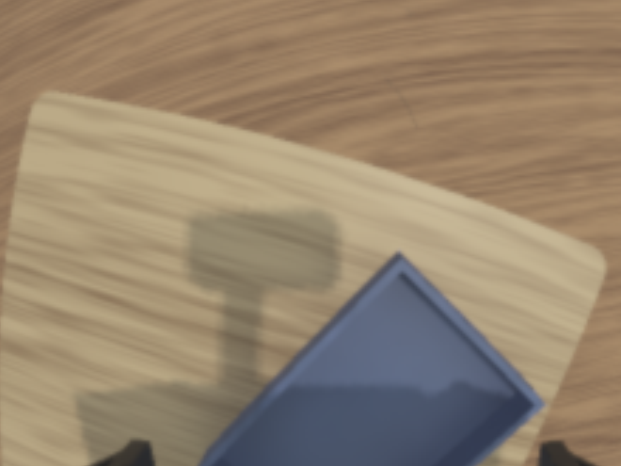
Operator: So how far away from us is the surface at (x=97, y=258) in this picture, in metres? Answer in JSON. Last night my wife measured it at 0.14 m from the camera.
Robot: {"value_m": 0.14}
